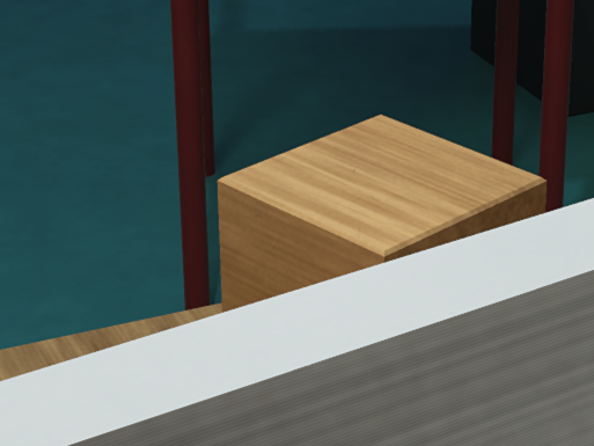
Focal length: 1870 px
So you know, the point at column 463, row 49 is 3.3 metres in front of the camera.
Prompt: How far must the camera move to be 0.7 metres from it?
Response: 2.6 metres

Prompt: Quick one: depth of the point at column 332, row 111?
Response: 3.054 metres

